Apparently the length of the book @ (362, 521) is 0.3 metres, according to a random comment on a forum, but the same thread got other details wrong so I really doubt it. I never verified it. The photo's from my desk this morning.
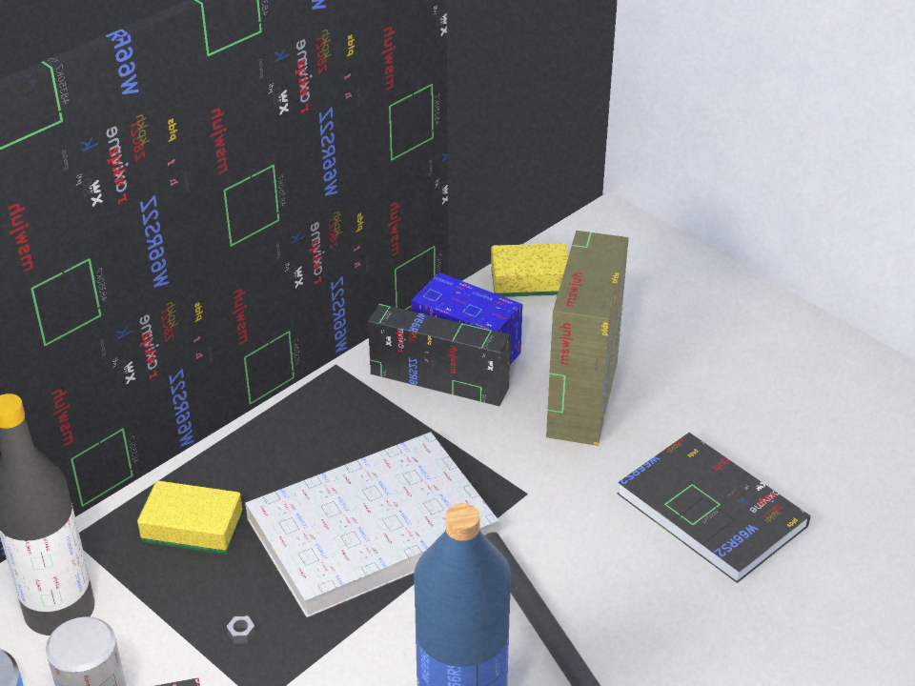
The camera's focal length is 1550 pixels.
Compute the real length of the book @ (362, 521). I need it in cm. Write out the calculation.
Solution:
Depth: about 173.3 cm
Endpoints: (272, 561), (467, 480)
Span in pixels = sqrt((467 - 272)^2 + (561 - 480)^2) = 211 px
Real span = depth * span in pixels / focal length = 173.3 * 211 / 1550 = 23.6 cm
